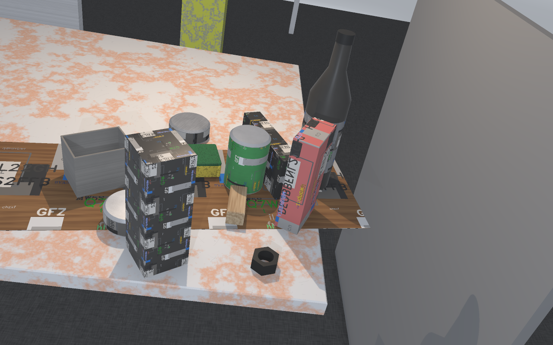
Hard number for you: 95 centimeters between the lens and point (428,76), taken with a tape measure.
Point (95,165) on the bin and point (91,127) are 18.2 centimeters apart.
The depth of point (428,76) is 95 centimeters.
